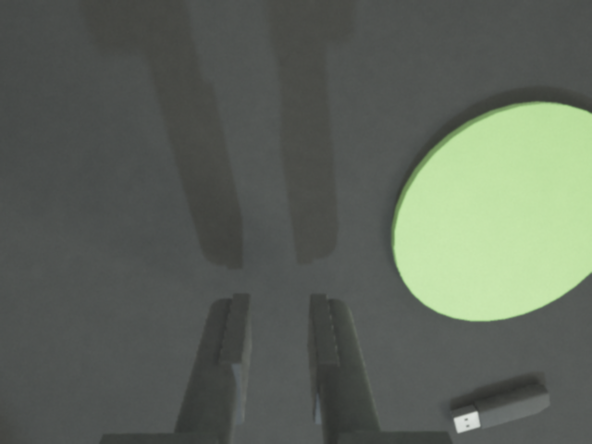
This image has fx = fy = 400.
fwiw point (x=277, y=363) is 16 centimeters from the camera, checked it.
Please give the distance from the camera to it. 16 centimeters
